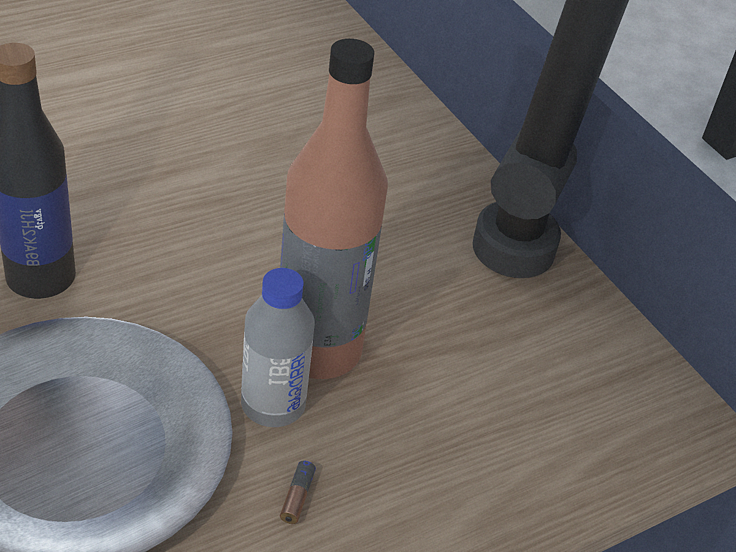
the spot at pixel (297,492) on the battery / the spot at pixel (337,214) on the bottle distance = 8in.
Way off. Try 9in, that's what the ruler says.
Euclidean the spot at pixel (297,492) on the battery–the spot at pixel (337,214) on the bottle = 9in.
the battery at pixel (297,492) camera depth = 38in.
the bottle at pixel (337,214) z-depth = 36in.
